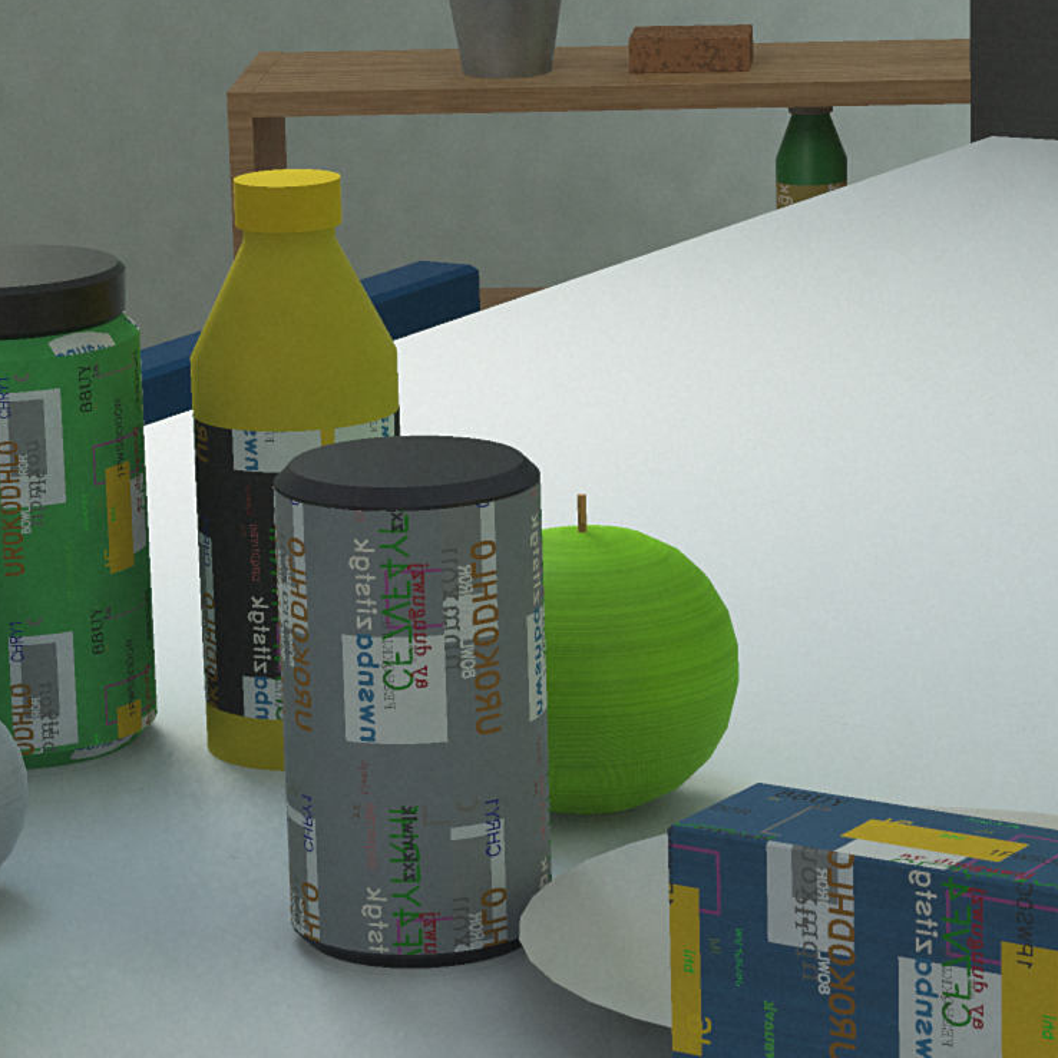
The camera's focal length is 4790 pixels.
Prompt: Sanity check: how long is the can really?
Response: Approx. 133 millimetres.

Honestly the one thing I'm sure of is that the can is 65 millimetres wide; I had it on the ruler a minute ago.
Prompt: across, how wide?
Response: 65 millimetres.

